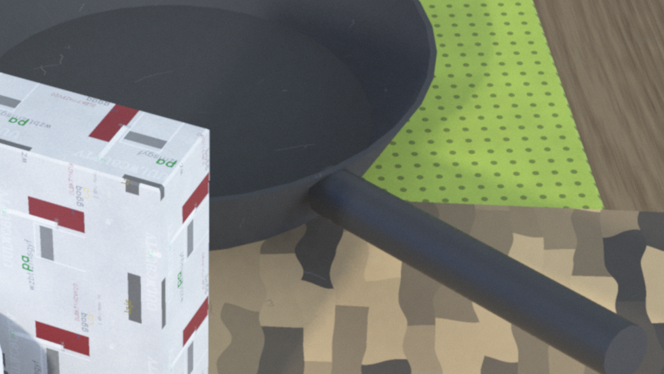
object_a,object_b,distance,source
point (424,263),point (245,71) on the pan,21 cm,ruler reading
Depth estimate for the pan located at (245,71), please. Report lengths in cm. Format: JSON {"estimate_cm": 101}
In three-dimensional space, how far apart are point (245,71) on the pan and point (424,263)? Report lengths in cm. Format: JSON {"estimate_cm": 21}
